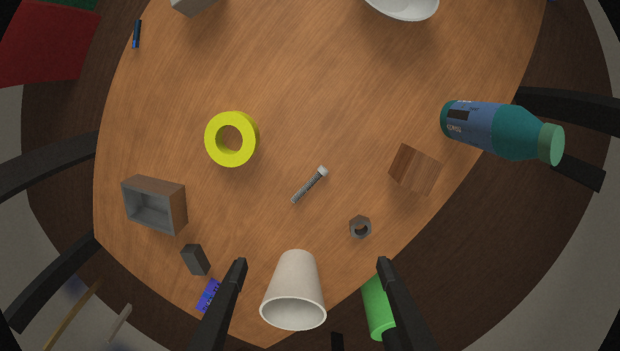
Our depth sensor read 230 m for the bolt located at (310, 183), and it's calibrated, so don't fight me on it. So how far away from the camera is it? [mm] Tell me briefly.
About 230 mm, going by the photo. Is 230 m a typo?

